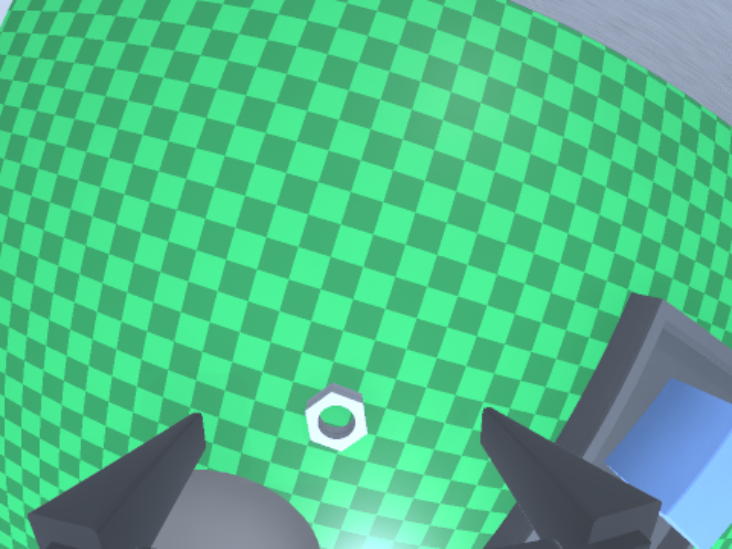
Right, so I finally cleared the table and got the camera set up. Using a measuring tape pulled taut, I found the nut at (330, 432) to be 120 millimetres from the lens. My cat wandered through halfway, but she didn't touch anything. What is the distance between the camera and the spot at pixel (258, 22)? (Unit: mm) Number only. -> 115
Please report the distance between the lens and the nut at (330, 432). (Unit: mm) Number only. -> 120
